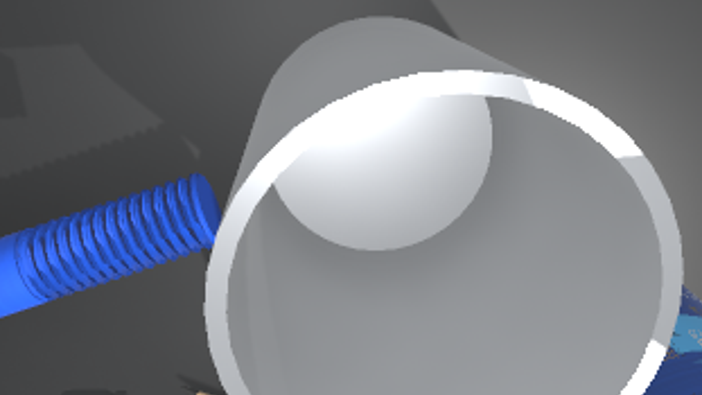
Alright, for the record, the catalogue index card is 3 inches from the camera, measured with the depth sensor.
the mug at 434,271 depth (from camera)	7 inches
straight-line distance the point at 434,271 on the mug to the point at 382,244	1 inch
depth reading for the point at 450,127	7 inches
